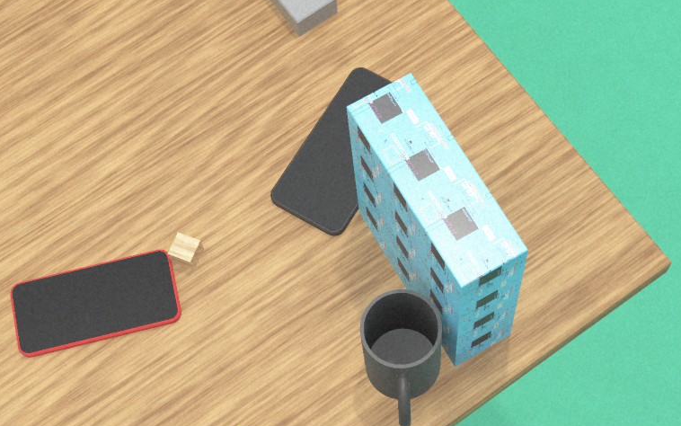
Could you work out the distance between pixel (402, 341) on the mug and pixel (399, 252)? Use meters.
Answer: 0.089 m.
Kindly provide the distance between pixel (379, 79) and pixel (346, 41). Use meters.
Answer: 0.056 m.
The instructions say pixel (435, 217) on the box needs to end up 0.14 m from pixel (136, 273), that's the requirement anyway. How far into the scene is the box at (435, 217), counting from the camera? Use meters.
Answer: 0.967 m.
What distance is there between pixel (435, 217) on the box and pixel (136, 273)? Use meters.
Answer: 0.338 m.
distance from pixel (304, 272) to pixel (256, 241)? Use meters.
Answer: 0.053 m.
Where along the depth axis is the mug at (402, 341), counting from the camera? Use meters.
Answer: 1.154 m.
